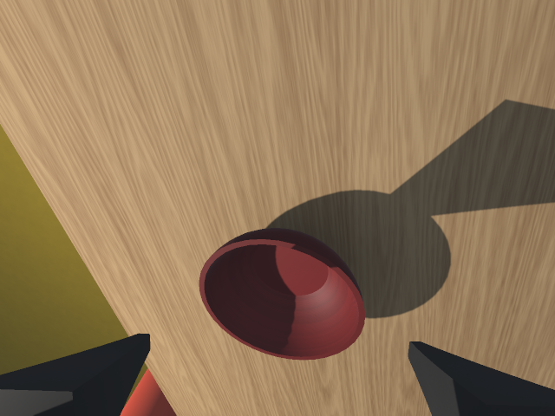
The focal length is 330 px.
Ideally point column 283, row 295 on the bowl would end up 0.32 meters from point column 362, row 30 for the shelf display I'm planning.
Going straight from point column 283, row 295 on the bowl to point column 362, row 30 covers 0.15 meters.
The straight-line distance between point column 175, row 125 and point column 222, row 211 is 0.05 meters.
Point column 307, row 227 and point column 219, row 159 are 0.06 meters apart.
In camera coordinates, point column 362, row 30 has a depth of 0.13 meters.
